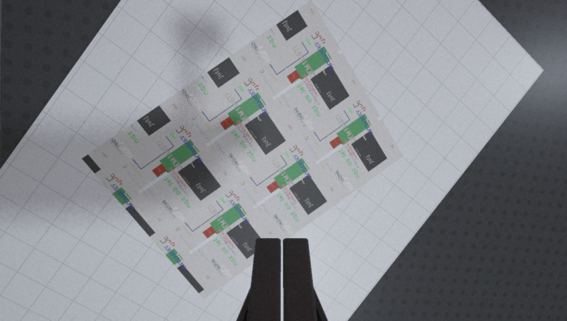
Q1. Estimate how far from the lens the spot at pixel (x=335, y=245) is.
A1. 41.4 cm

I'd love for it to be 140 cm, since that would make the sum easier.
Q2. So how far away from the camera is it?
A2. 41.4 cm

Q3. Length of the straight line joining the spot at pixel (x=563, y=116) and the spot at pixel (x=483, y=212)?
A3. 16.3 cm

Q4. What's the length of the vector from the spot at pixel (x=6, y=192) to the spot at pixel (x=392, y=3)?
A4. 46 cm

